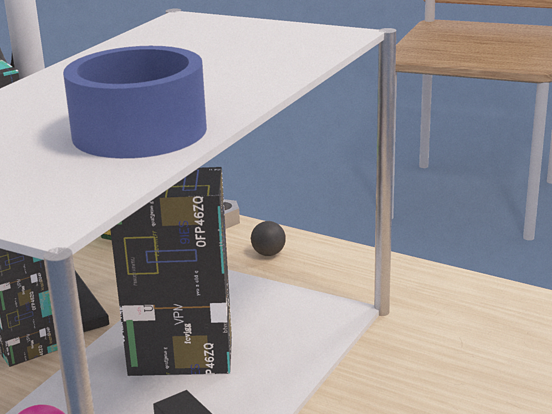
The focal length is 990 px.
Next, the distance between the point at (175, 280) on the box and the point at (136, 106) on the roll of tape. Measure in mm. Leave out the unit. 271
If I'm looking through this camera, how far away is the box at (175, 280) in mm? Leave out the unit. 871
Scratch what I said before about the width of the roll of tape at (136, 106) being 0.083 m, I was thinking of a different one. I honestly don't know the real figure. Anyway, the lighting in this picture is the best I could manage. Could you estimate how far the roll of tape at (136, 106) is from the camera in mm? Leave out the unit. 630
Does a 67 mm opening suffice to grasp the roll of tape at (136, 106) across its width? no
